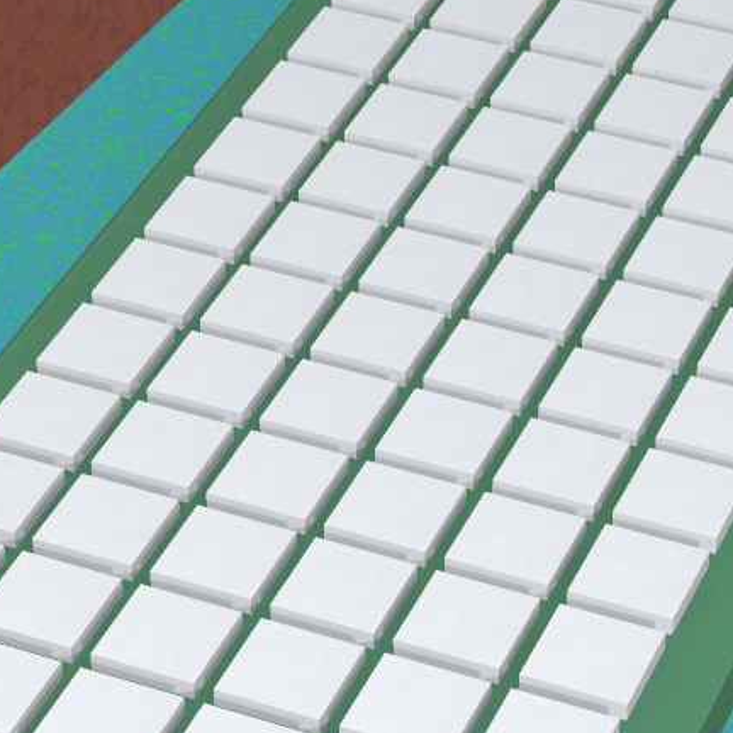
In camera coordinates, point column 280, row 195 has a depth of 57 cm.
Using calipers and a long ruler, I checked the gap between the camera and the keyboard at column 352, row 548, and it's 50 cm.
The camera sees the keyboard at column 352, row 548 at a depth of 50 cm.
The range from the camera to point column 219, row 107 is 60 cm.
